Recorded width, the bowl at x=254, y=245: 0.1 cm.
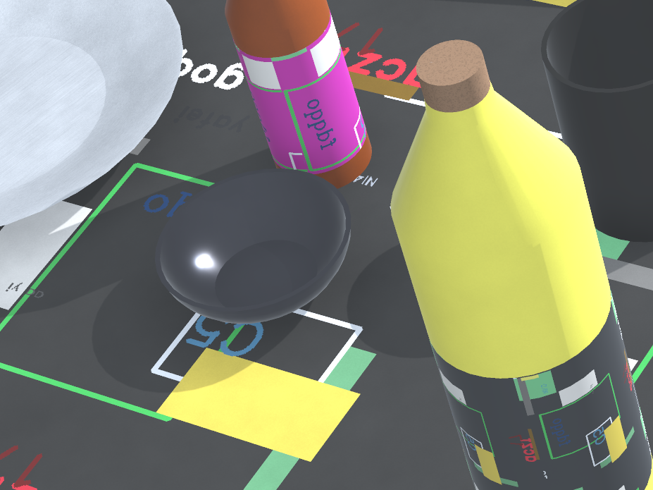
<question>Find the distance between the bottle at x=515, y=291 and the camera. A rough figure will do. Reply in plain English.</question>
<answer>The camera is 1.4 m from the bottle at x=515, y=291.</answer>
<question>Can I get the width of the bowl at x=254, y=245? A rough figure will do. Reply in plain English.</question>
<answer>I think there's been a mix-up: it looks like 0.1 m, not 0.1 cm.</answer>
